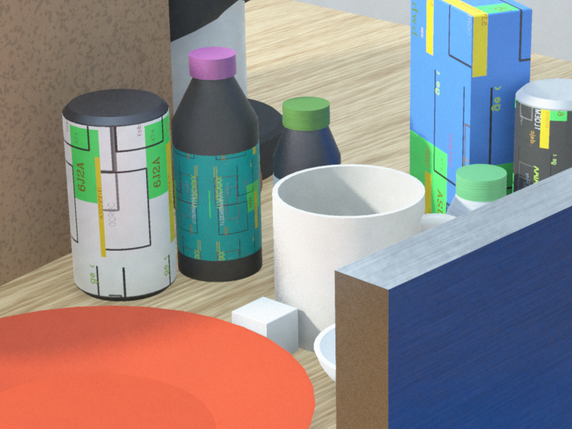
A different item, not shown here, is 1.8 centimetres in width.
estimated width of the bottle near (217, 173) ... 5.5 centimetres
